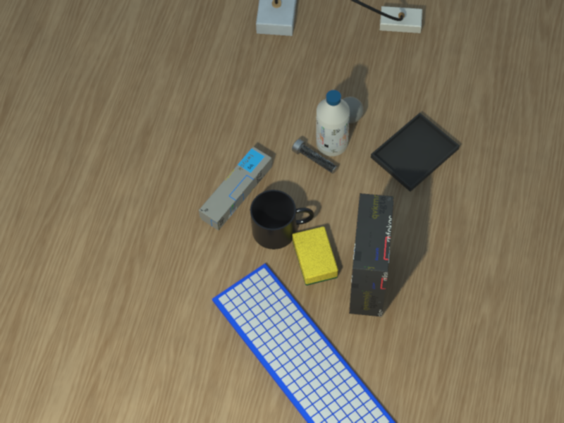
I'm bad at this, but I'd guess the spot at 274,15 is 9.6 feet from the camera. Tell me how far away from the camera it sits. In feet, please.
8.5 feet.
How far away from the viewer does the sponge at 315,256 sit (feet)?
7.6 feet.
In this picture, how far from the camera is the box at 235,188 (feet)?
7.8 feet.
